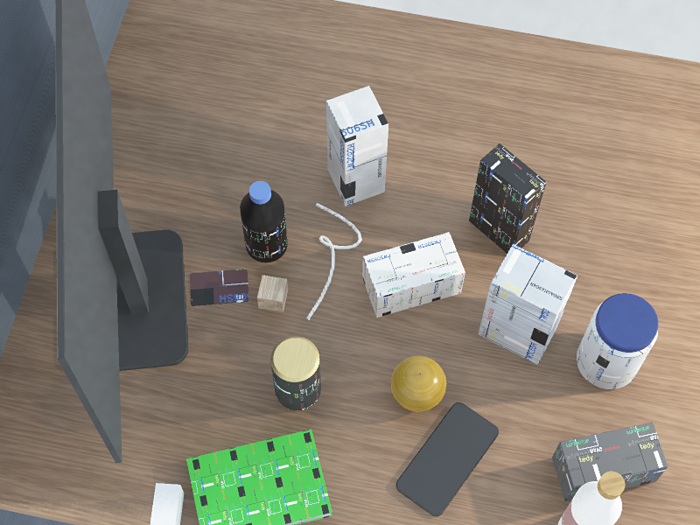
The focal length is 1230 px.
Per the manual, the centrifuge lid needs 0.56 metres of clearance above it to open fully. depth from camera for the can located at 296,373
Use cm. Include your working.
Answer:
Real span ≈ 6.3 cm
Edge pixels: (273, 376), (320, 370)
Apparent span = √((320 − 273)² + (376 − 370)²) = 47 px
Distance from the camera = focal length × real span ÷ apparent span = 1230 × 6.3 ÷ 47 = 164.9 cm
